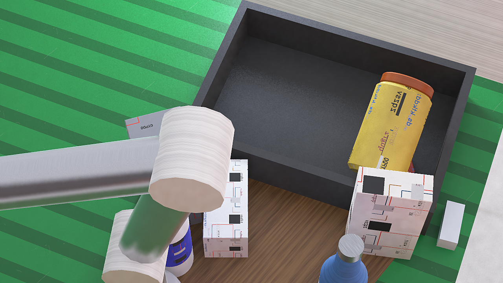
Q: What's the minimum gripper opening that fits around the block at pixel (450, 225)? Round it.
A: It measures about 0.03m.
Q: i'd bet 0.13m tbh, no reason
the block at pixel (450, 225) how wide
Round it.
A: 0.03m
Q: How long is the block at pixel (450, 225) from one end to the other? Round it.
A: around 0.07m
